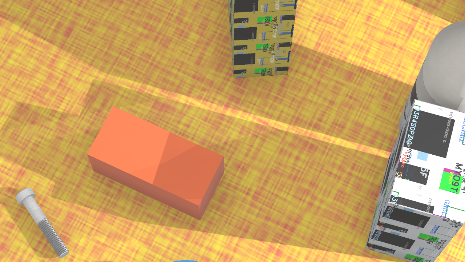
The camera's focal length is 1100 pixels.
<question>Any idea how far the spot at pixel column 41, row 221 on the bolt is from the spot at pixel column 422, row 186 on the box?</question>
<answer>about 38.9 cm</answer>
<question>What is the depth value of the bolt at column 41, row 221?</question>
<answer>about 110.9 cm</answer>
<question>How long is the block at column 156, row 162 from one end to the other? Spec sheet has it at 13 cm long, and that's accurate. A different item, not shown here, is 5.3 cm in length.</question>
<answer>13 cm</answer>
